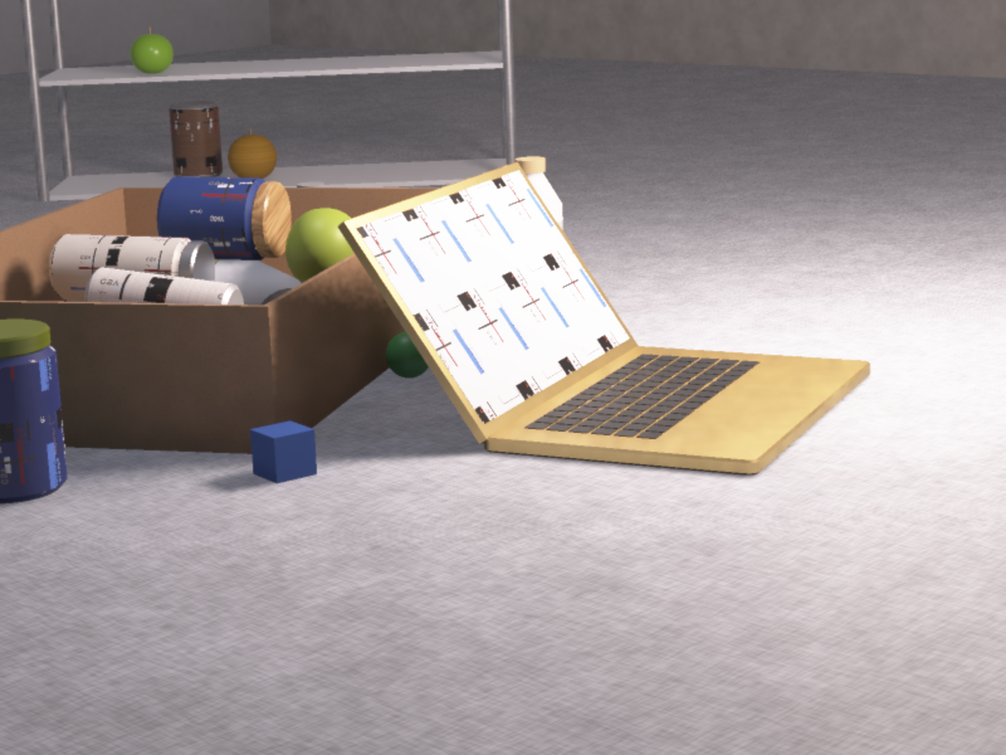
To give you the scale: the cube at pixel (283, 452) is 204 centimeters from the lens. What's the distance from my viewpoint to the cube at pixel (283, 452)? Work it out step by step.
Distance ≈ 204.0 cm (given)
So the depth is 204.0 cm.
